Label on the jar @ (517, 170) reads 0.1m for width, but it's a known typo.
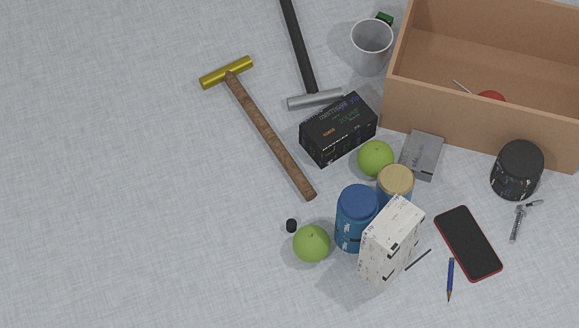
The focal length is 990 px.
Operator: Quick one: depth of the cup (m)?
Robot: 1.98m
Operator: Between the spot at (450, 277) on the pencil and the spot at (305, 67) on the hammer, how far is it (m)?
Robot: 0.51m
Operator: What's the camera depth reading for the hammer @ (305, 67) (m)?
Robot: 1.96m
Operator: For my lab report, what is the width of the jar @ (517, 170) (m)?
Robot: 0.08m
